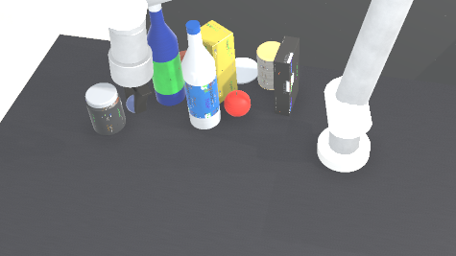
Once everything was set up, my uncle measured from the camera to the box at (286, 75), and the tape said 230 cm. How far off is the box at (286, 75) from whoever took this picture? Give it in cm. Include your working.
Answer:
Depth ≈ 230.0 cm, as given
So the depth is 230.0 cm.
